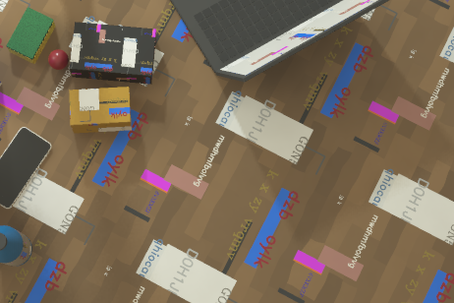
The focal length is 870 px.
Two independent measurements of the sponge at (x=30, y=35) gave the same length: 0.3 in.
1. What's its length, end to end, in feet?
About 0.3 feet, going by the photo. Is 0.3 in a typo?
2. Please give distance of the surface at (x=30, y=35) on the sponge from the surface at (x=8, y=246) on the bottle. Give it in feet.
1.4 feet
